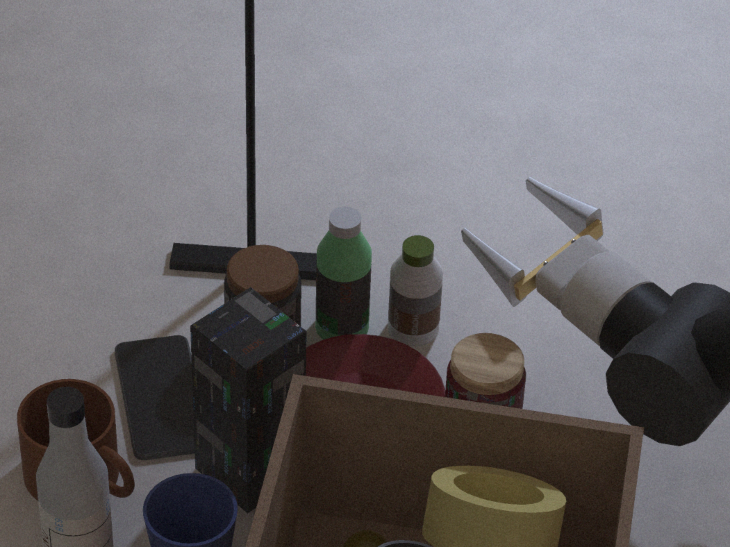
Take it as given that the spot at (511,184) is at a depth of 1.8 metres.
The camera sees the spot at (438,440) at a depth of 1.5 metres.
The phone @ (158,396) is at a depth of 1.6 metres.
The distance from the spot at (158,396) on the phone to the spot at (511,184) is 0.3 metres.
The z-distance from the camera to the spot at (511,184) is 1.8 metres.
